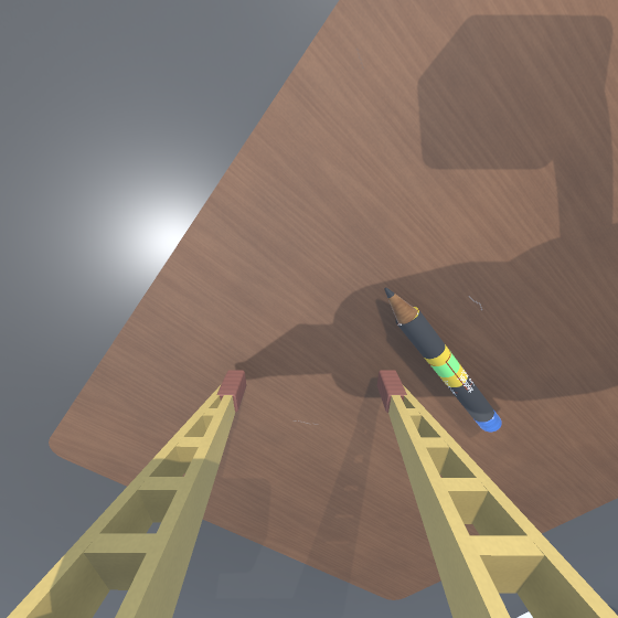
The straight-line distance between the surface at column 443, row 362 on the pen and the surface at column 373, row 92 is 0.103m.
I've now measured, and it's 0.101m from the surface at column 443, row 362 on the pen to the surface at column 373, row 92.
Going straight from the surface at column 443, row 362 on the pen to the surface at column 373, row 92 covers 0.101m.
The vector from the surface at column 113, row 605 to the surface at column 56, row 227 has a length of 0.316m.
